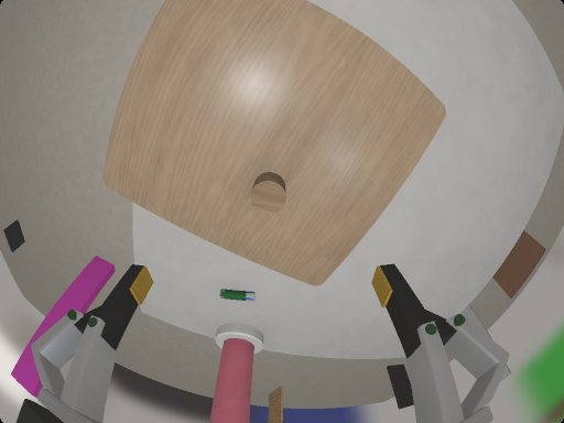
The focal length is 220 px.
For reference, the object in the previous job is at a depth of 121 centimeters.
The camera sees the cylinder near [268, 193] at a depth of 20 centimeters.
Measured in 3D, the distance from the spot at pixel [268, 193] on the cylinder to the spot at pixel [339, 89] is 12.3 centimeters.
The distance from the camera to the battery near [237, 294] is 28.9 centimeters.
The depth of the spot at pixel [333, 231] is 25.2 centimeters.
